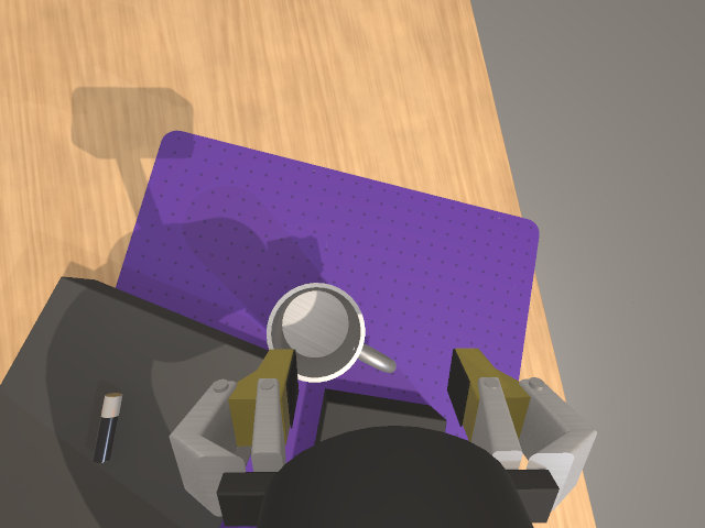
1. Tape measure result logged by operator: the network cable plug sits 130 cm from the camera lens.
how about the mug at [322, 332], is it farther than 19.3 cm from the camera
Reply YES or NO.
YES
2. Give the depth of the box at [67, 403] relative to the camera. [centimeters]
23.8
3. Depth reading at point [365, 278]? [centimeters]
31.5
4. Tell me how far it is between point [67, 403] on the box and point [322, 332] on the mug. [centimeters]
19.1
